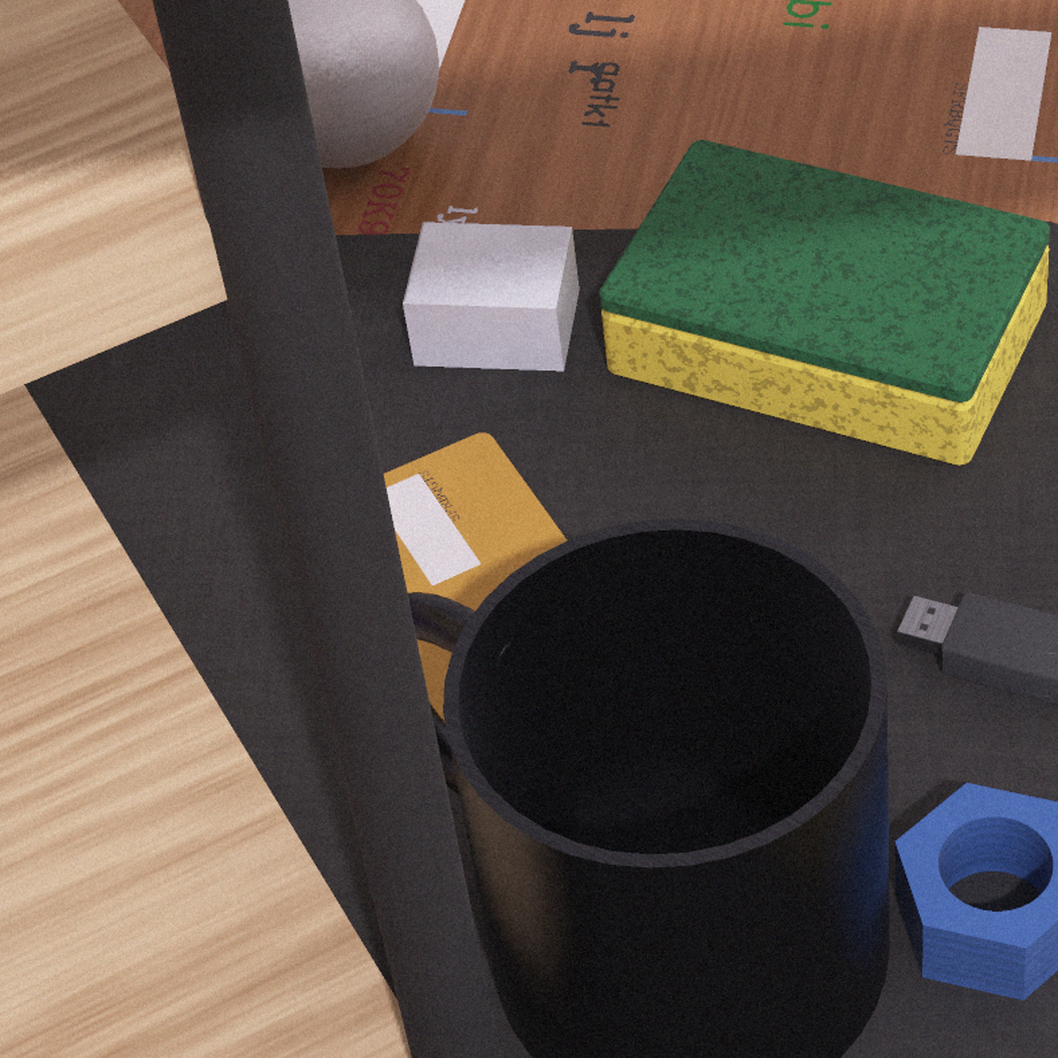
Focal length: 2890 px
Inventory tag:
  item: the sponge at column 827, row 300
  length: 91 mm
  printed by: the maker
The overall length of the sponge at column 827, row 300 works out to 91 mm.
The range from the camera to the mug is 566 mm.
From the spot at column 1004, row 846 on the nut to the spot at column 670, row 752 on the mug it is 68 mm.
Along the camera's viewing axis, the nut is 555 mm out.
